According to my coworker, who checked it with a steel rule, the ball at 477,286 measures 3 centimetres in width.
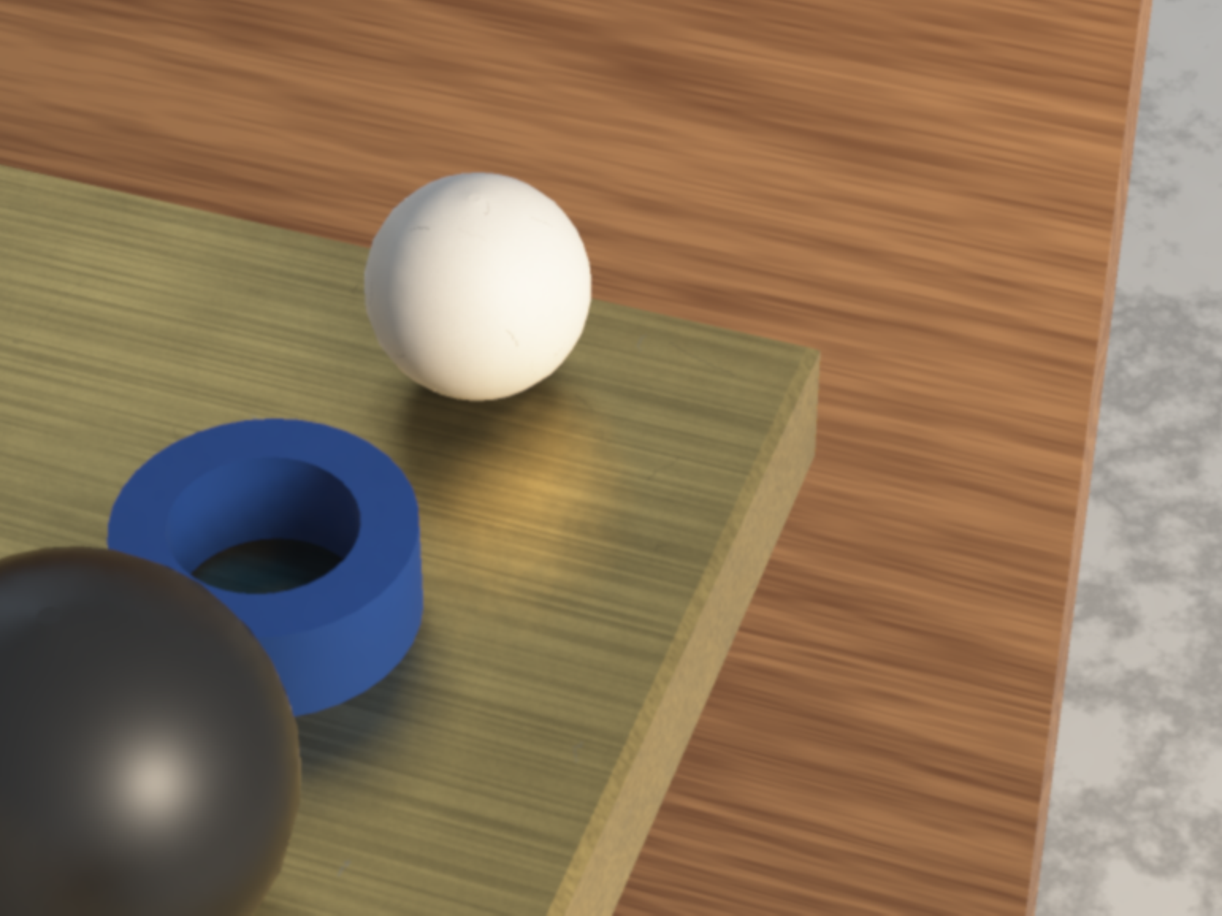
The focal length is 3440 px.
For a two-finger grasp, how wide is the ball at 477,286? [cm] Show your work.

True span ~ 3.0 cm (from the question)
So the width is 3.0 cm.
